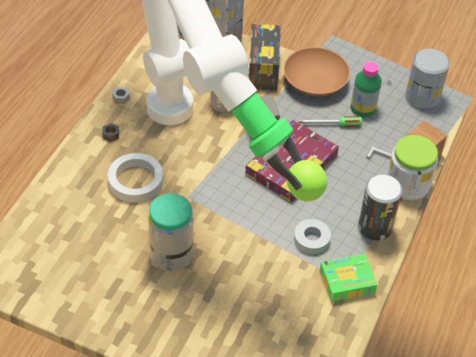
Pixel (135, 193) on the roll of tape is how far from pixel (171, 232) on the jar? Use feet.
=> roughly 0.7 feet
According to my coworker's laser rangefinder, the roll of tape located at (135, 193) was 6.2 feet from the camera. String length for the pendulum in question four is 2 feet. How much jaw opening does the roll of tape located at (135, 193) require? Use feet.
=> roughly 0.3 feet
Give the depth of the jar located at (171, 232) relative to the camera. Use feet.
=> roughly 5.6 feet
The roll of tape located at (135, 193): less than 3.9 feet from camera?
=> no
